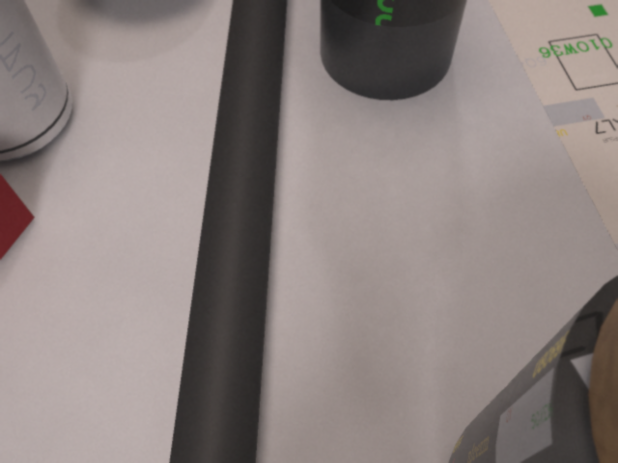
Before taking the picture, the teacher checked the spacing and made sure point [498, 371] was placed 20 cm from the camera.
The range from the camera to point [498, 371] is 20 cm.
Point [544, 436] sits 10 cm from the camera.
